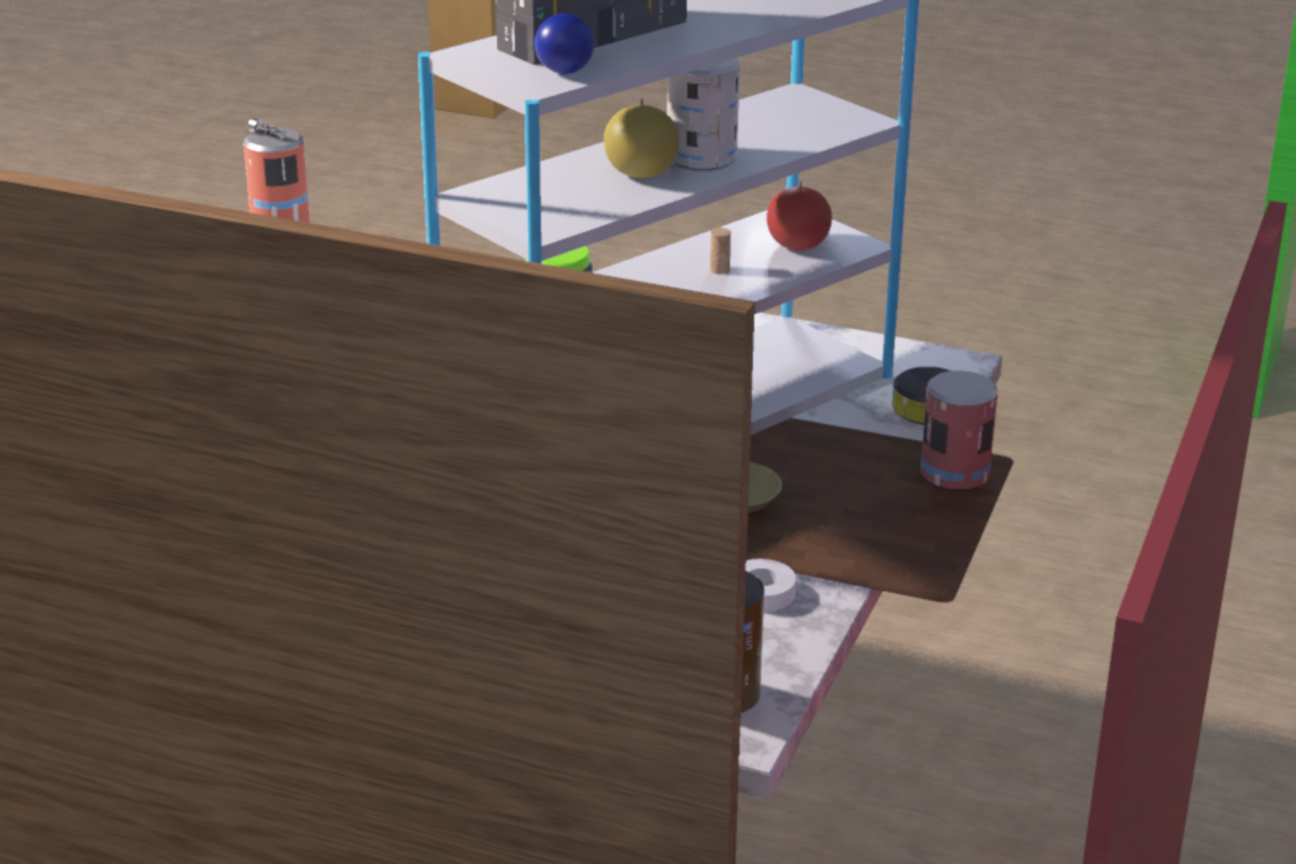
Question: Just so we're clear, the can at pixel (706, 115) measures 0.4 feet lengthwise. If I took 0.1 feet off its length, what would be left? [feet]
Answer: 0.3

